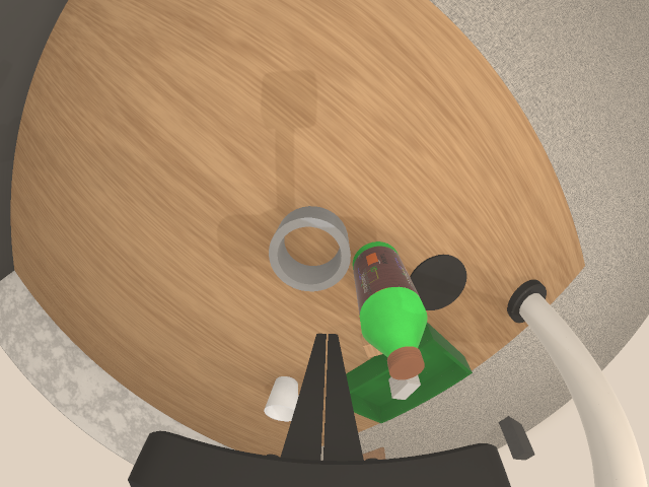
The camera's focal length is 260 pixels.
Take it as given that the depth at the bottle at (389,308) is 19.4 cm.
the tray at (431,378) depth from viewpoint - 40.5 cm
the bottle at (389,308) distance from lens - 19.4 cm
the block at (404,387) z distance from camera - 35.3 cm
